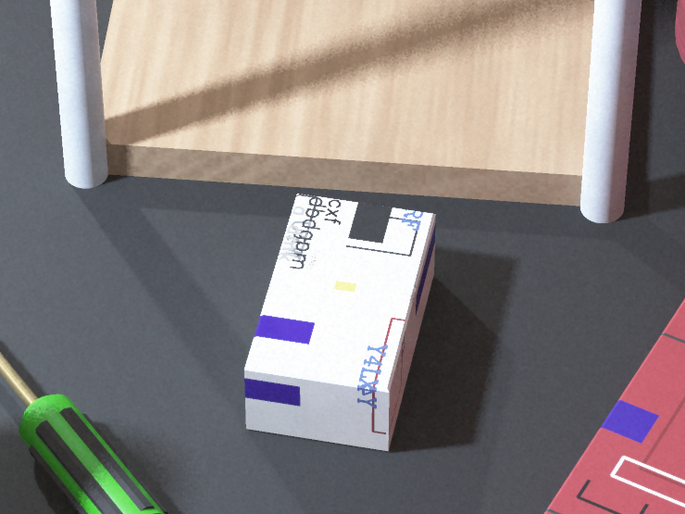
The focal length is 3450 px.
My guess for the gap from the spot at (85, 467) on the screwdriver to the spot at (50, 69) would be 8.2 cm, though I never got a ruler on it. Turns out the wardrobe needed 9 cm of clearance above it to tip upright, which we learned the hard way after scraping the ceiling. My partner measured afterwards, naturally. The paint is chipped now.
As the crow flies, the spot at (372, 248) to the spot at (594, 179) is 7.7 cm.
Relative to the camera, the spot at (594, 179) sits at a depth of 103.2 cm.
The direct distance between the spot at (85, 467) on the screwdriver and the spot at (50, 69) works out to 17.9 cm.
